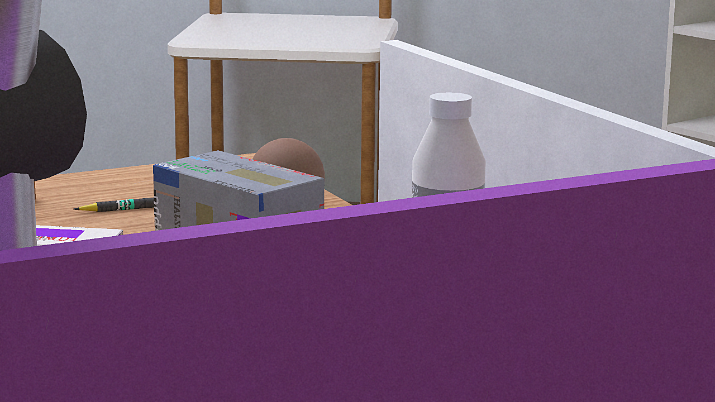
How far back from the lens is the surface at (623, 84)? Approx. 3546 millimeters.
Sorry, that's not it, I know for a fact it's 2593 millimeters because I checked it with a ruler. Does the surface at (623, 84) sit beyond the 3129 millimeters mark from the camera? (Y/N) N.
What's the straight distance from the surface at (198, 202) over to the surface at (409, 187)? Approx. 317 millimeters.
